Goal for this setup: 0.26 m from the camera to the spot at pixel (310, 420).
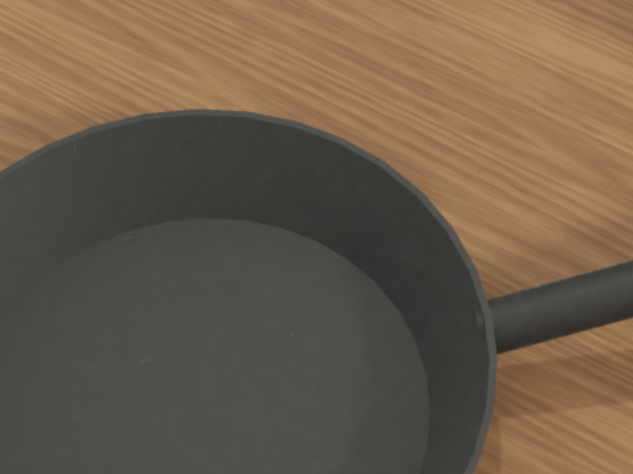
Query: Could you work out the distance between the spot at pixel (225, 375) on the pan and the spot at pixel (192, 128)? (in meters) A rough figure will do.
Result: 0.1 m.
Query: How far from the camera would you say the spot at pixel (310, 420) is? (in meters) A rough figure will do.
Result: 0.92 m.
